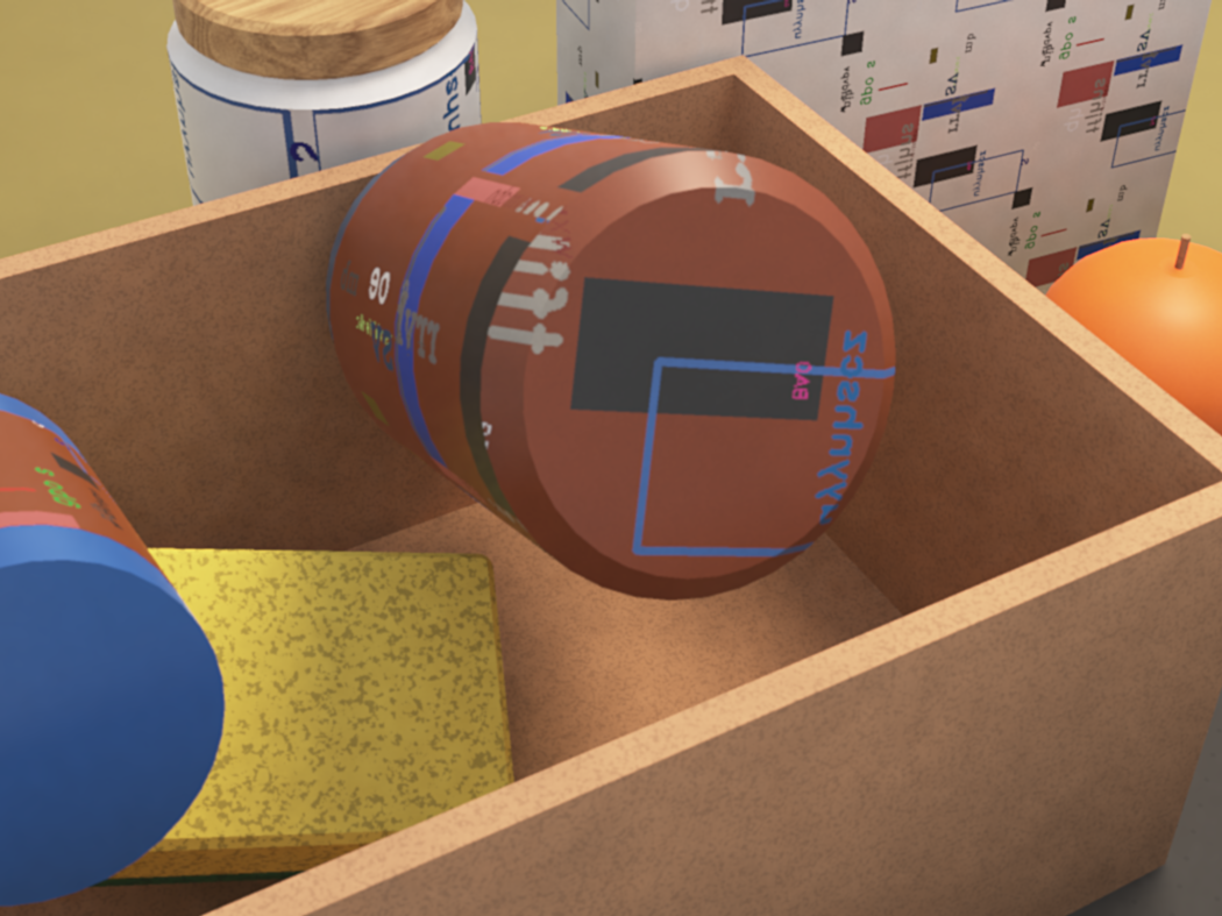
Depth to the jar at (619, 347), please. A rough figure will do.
0.34 metres

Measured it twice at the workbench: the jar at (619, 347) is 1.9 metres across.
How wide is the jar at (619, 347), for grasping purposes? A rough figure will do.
About 0.08 metres, going by the photo. Is 1.9 metres a typo?

